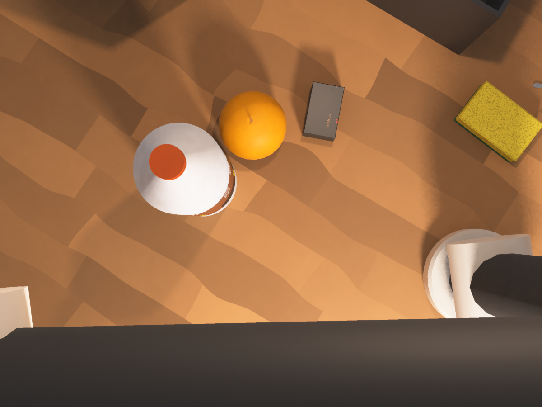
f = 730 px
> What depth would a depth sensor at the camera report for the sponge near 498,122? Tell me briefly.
0.9 metres from the camera.
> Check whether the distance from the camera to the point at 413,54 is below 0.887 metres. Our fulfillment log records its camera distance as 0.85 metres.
Yes
